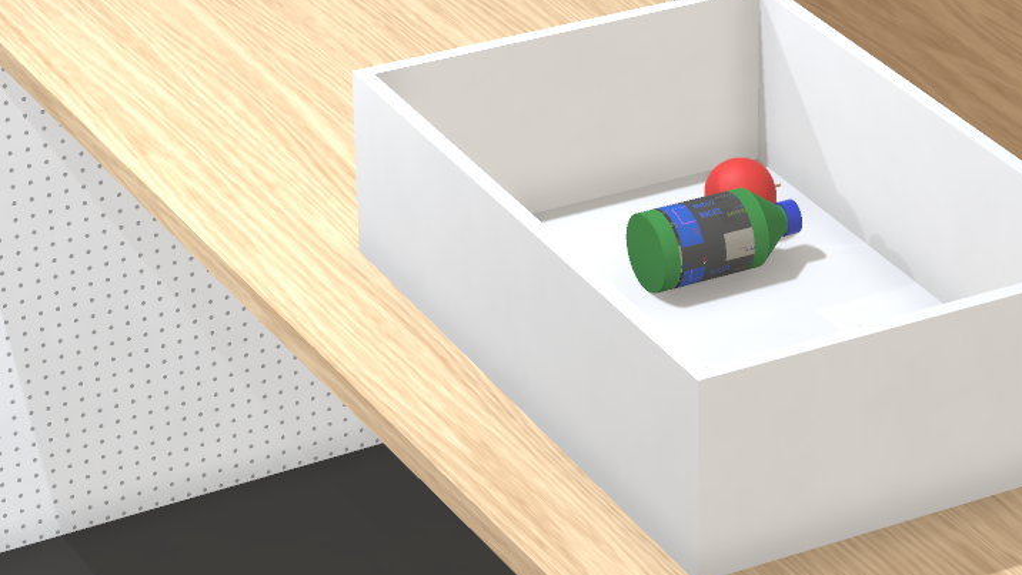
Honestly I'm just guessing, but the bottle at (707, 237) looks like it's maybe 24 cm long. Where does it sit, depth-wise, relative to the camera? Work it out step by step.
Actual span ≈ 15.1 cm
Endpoints: (630, 257), (799, 215)
Apparent span = √((799 − 630)² + (257 − 215)²) = 174 px
Focal length ≈ 3780 px
Distance = focal length × actual span / apparent span = 3780 × 15.1 / 174 = 328.0 cm
